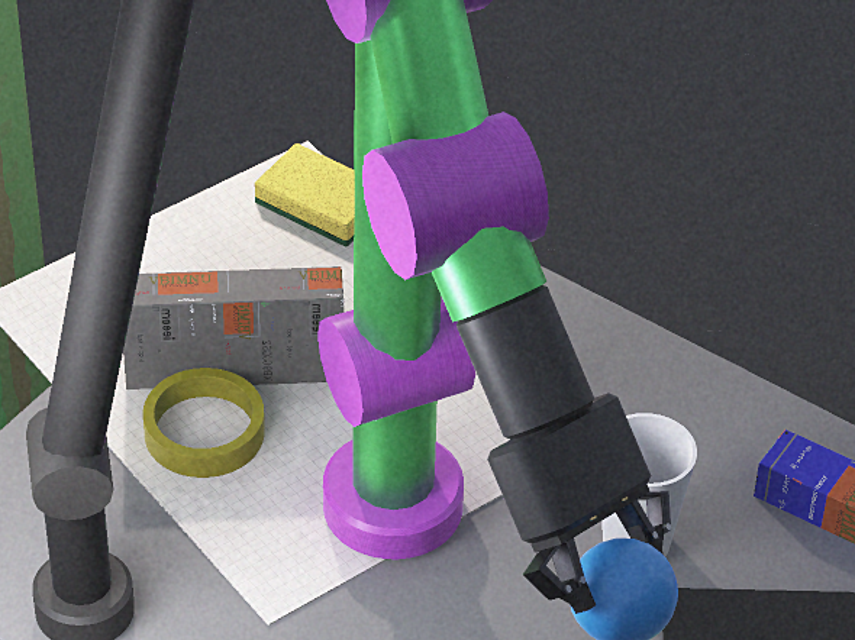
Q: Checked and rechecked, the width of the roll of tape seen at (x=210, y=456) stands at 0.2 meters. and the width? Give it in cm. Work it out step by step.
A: Real span = 20.0 cm, as given
Answer: 20.0 cm
